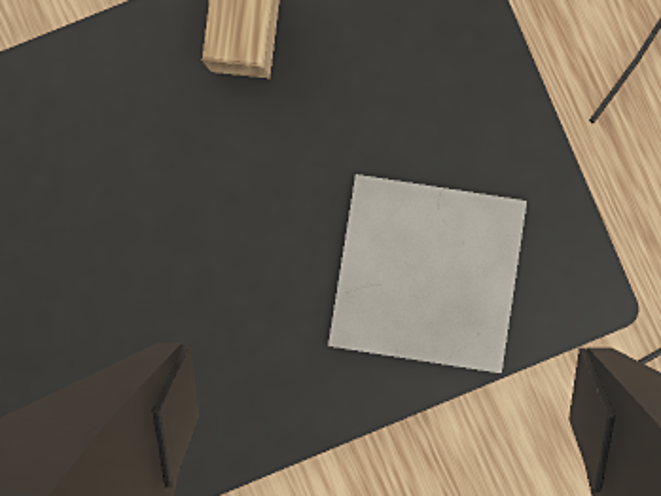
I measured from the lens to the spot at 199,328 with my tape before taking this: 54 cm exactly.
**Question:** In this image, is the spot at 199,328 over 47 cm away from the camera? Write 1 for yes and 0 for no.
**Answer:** 1

